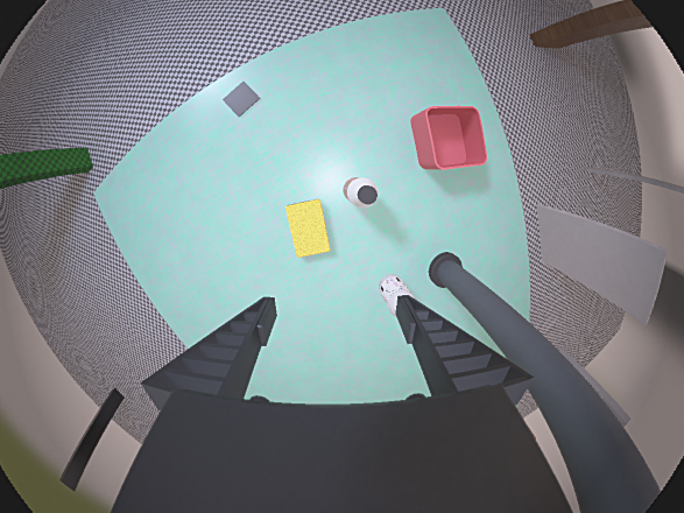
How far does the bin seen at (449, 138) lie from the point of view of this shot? 475 mm
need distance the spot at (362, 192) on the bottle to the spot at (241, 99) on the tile 333 mm
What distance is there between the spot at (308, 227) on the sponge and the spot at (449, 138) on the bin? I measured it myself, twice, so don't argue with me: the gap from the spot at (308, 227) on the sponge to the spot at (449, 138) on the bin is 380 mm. 380 mm
